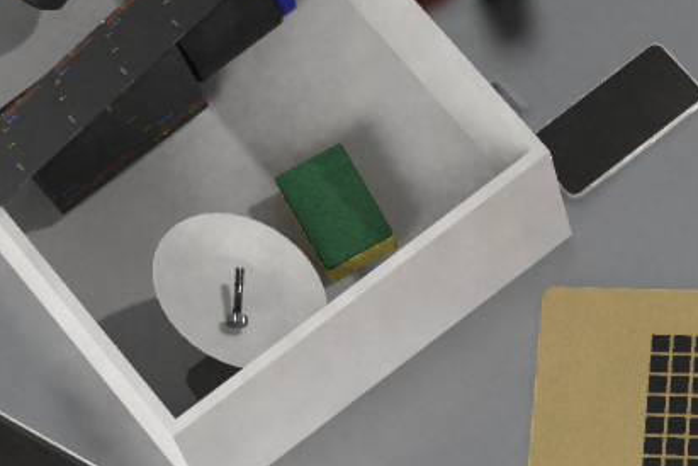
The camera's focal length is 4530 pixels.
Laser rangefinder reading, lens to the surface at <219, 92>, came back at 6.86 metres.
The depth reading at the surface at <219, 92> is 6.86 metres.
